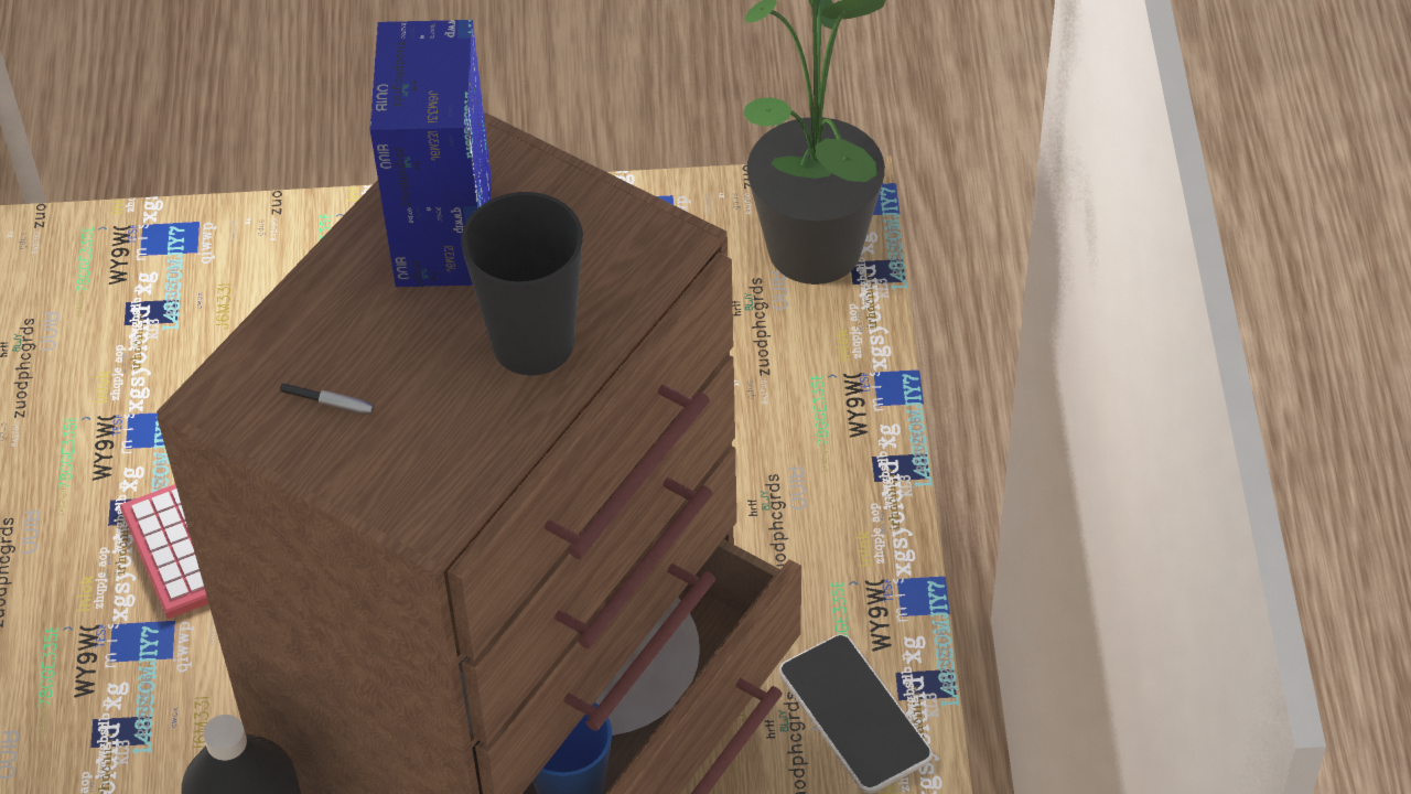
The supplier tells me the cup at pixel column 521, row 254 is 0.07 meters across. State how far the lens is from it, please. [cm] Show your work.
Actual span ~ 7.0 cm (as stated)
Endpoints: (477, 298), (580, 267)
Apparent span = sqrt((580 - 477)**2 + (298 - 267)**2) = 108 px
Focal length ~ 2980 px
Depth = focal length * actual span / apparent span = 2980 * 7.0 / 108 = 193.1 cm
